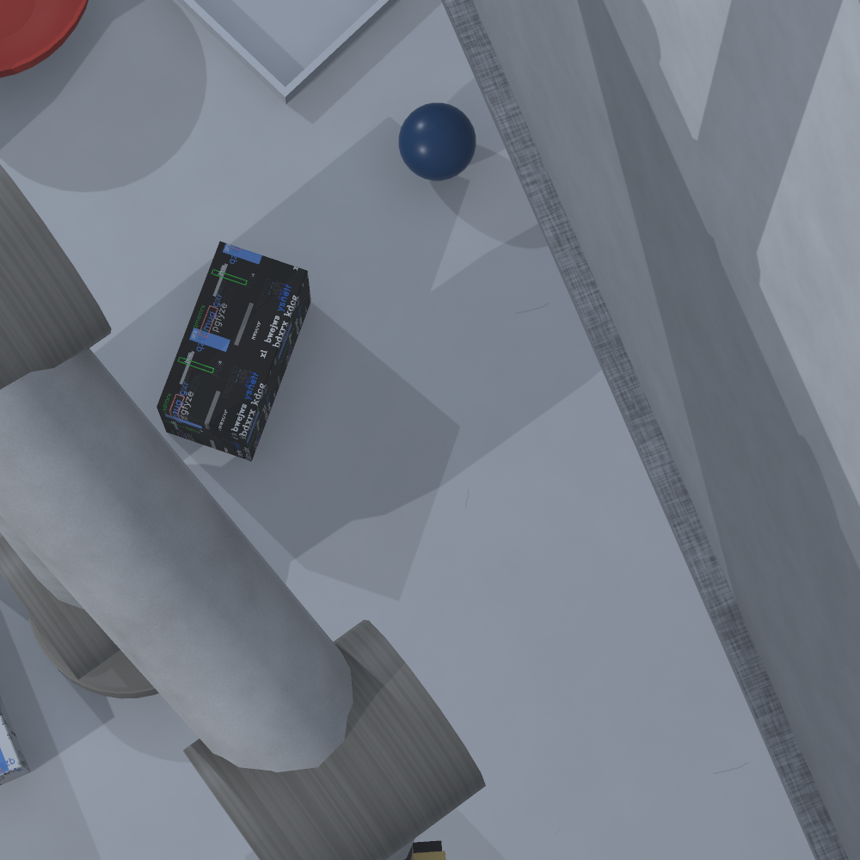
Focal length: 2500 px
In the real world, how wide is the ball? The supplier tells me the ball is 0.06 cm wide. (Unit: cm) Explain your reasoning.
0.06 cm can't be right, so I'll go by the picture.
Distance from the camera ≈ 181.1 cm
Opposite edges: (399, 141), (476, 141)
Span in the image = 476 - 399 = 77 px
Physical span = distance from the camera × span in the image / focal length = 181.1 × 77 / 2500 = 5.6 cm
